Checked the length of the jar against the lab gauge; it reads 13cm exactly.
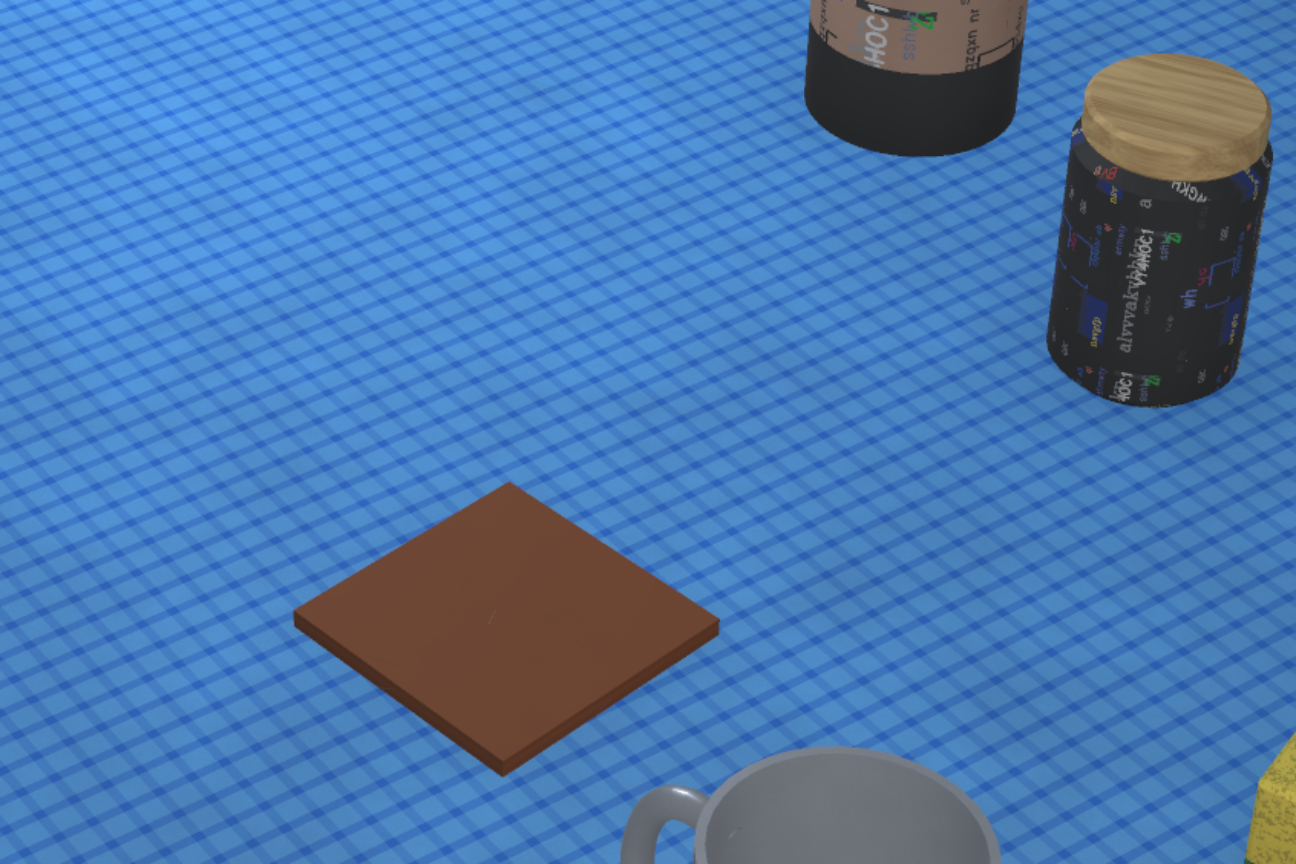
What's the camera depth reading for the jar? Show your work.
True size ≈ 13.0 cm (given)
Opposite edges: (1139, 407), (1183, 55)
Apparent size = √((1183 - 1139)² + (407 - 55)²) = 355 px
Focal length ≈ 3580 px
Depth = focal length × true size / apparent size = 3580 × 13.0 / 355 = 131.1 cm
